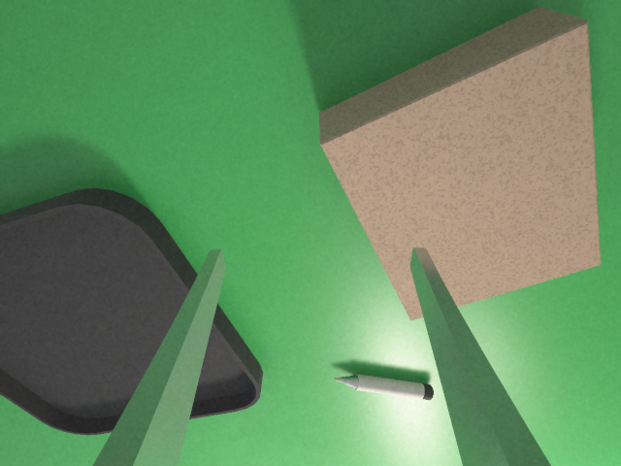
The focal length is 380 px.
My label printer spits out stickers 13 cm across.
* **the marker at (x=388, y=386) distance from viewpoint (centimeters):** 34
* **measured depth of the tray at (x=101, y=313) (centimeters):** 30
